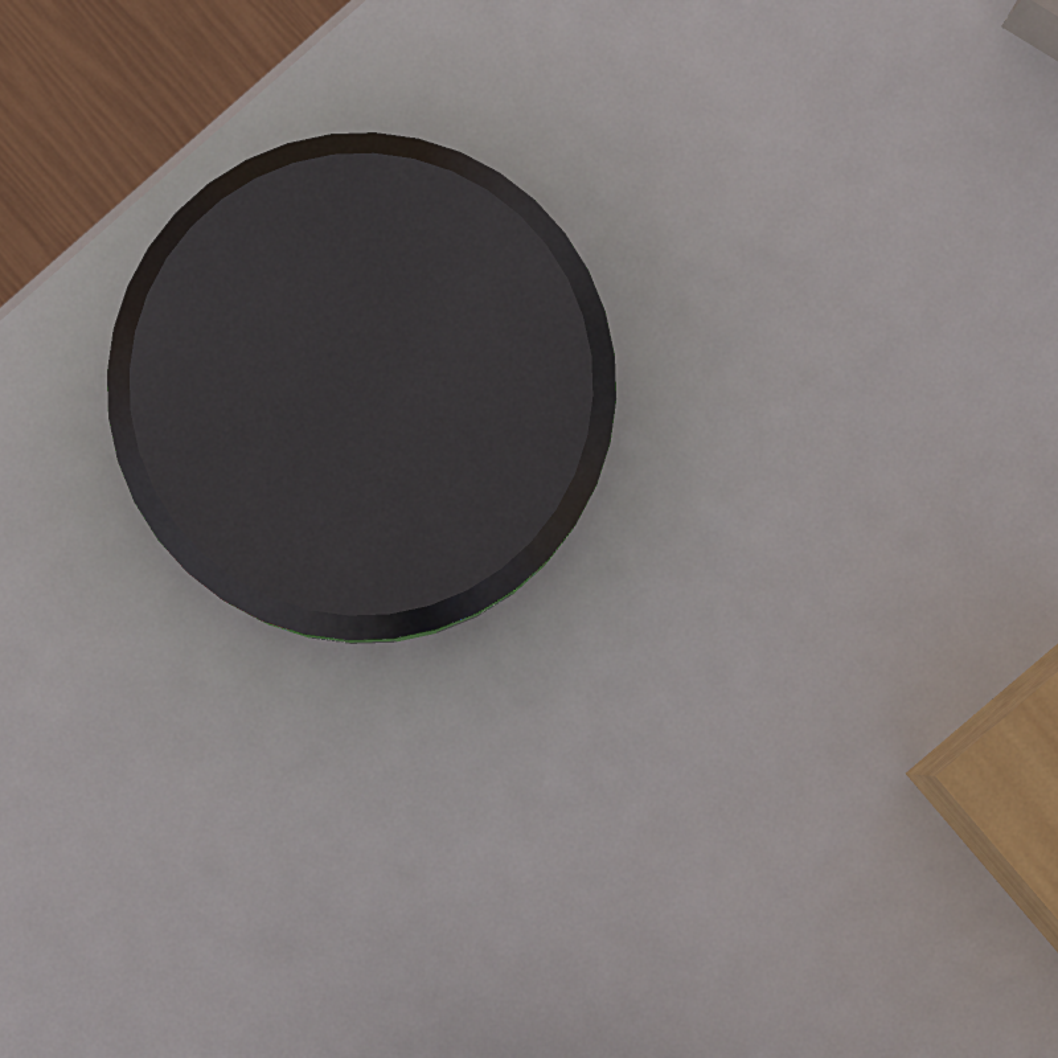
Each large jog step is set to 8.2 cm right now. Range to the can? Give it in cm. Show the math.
True span ≈ 8.4 cm
Edges: (138, 267), (585, 506)
Span in pixels = sqrt((585 - 138)^2 + (506 - 267)^2) = 507 px
Focal length ≈ 4410 px
Distance = focal length * true span / span in pixels = 4410 * 8.4 / 507 = 73.1 cm
